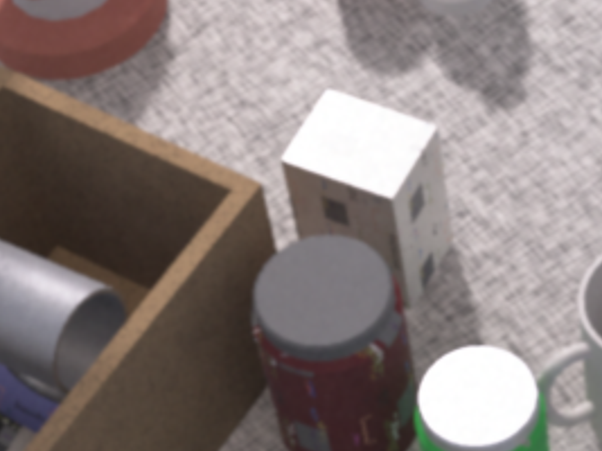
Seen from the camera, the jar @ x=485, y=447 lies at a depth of 1.45 metres.
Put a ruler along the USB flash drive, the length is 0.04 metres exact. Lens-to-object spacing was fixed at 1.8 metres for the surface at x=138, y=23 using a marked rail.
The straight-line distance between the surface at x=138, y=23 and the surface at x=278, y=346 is 0.39 metres.
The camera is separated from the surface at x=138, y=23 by 1.8 metres.
